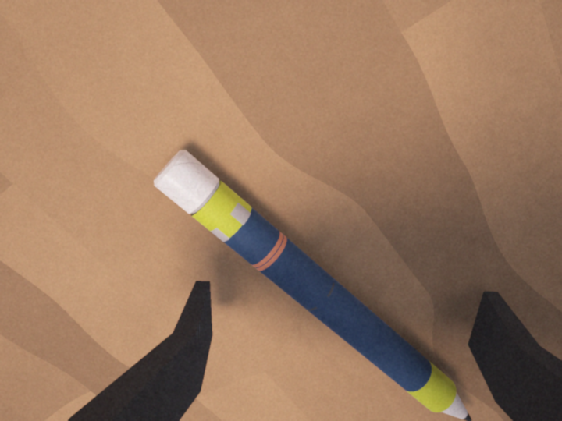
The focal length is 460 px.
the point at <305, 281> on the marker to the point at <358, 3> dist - 76 millimetres
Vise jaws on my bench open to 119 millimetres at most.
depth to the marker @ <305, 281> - 135 millimetres
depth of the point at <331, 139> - 124 millimetres
